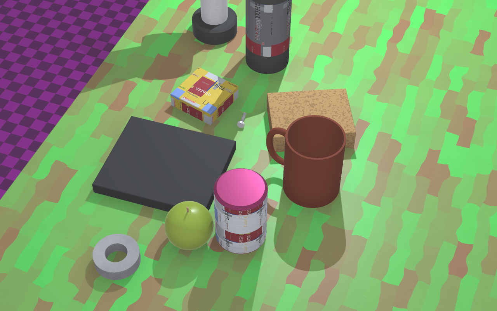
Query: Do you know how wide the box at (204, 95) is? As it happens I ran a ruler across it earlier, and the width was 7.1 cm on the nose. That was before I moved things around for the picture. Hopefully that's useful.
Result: According to the information above, 7.1 cm.
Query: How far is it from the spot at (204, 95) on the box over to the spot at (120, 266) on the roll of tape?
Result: It comes to 27.8 cm.
